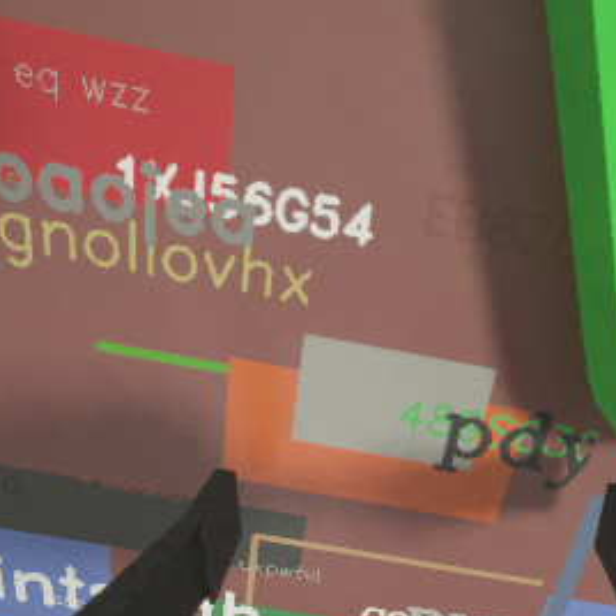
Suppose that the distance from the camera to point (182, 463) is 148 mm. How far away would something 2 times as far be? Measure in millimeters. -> 296 mm
